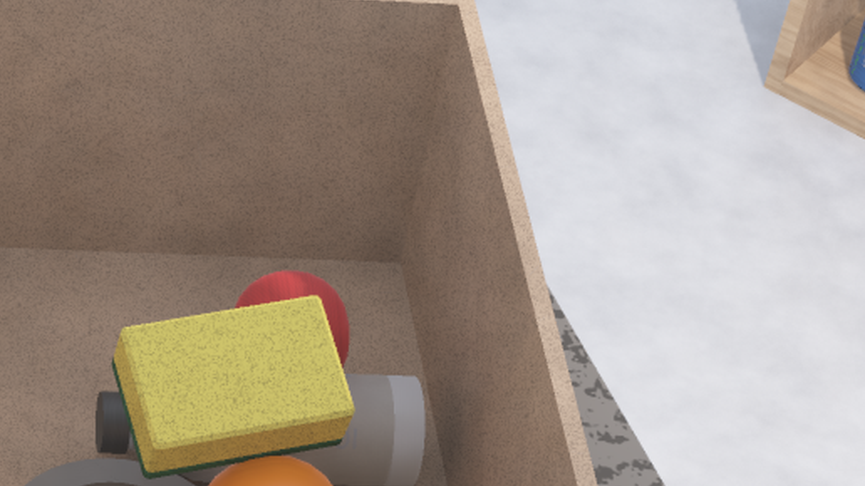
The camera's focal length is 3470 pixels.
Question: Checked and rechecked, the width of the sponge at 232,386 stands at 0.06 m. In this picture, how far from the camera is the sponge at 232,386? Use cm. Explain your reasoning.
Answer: True size = 6.0 cm (from the question)
Edge pixels: (220, 312), (246, 460)
Apparent size = sqrt((246 - 220)^2 + (460 - 312)^2) = 150 px
Depth = focal length * true size / apparent size = 3470 * 6.0 / 150 = 138.8 cm
